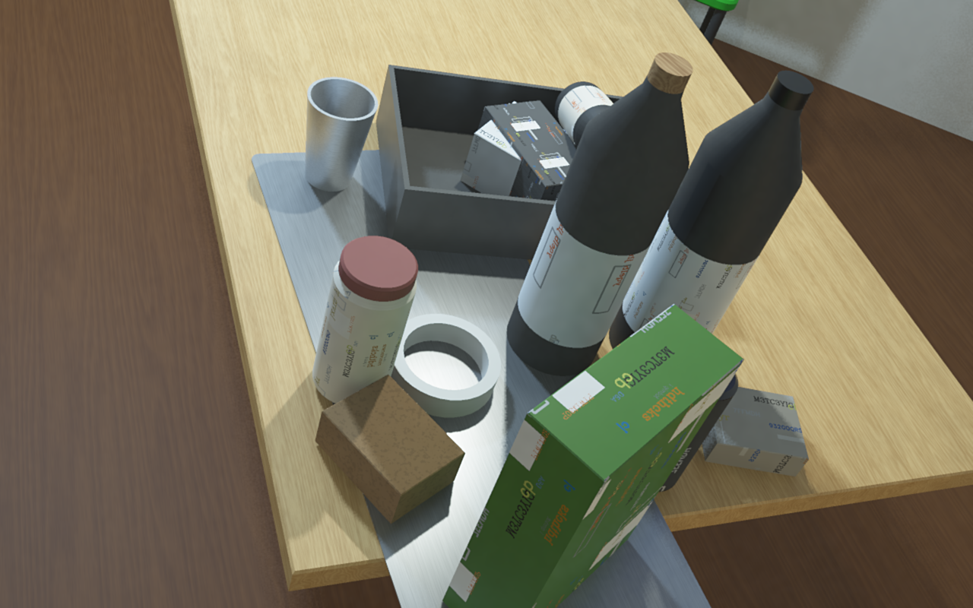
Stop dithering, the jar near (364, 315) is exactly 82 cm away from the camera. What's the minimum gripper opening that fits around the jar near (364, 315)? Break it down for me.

Depth = 82.0 cm (your figure)
Endpoints: (324, 312), (404, 330)
Size in the image = √((404 - 324)² + (330 - 312)²) = 82 px
Focal length ≈ 1060 px
Actual size = depth · size in the image / focal length = 82.0 · 82 / 1060 = 6.3 cm
